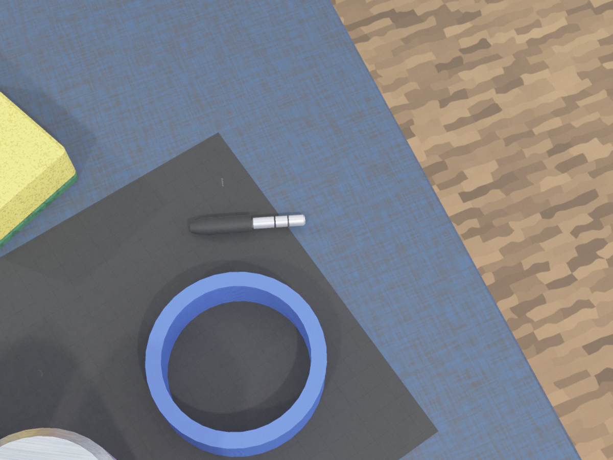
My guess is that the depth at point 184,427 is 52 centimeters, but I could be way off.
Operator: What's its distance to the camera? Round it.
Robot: 42 centimeters
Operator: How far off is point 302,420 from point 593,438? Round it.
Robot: 83 centimeters
